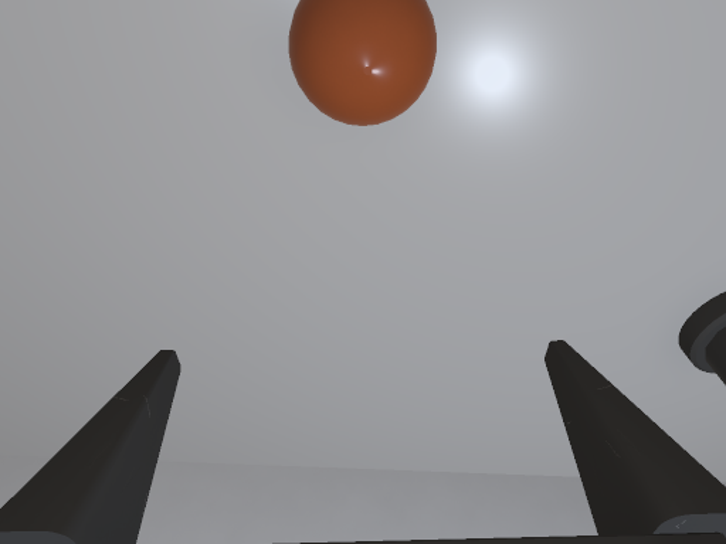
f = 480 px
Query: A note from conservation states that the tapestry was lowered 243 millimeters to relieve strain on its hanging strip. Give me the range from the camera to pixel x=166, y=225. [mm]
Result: About 307 millimeters from the camera.
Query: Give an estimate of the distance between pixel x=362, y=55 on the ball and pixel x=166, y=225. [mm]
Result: Somewhere around 182 millimeters.
